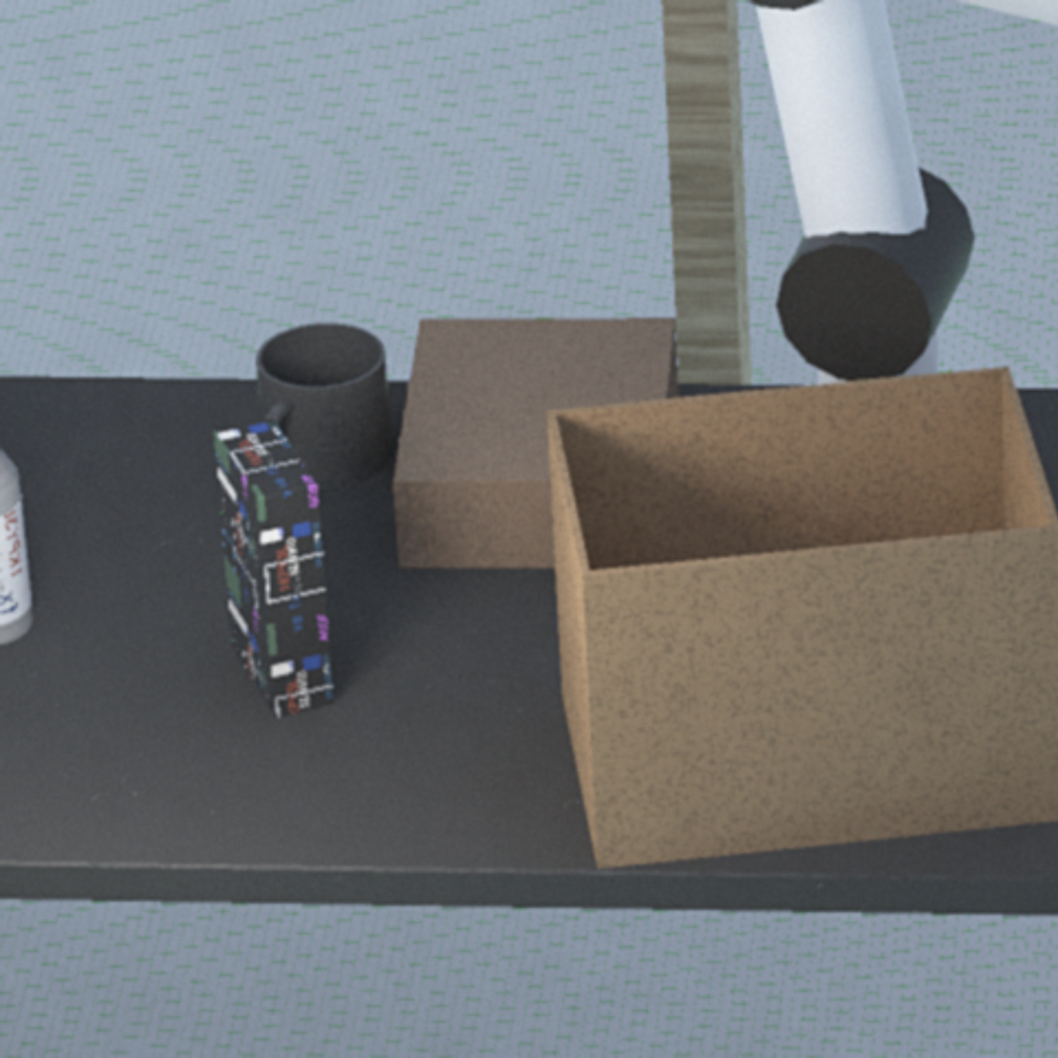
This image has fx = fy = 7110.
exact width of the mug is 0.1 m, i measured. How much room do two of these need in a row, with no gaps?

0.2 m.

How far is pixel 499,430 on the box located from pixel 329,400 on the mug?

Around 0.14 m.

